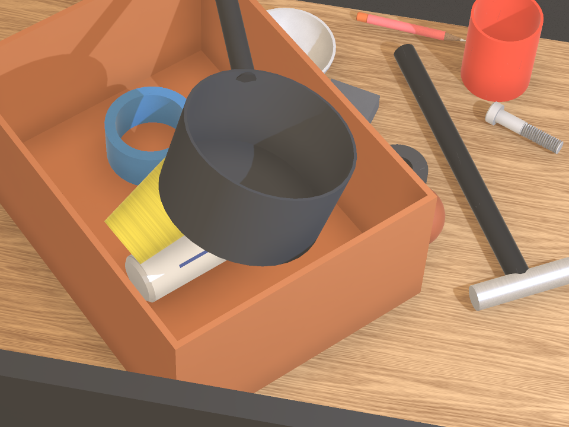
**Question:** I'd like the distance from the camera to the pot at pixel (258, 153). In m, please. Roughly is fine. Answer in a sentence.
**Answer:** The scene depth at the pot at pixel (258, 153) is 1.8 m.

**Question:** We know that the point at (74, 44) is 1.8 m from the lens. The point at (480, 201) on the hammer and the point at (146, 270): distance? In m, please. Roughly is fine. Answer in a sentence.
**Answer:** The point at (480, 201) on the hammer and the point at (146, 270) are 0.3 m apart.

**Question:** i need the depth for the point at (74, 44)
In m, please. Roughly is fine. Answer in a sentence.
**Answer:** Relative to the camera, the point at (74, 44) sits at a depth of 1.8 m.

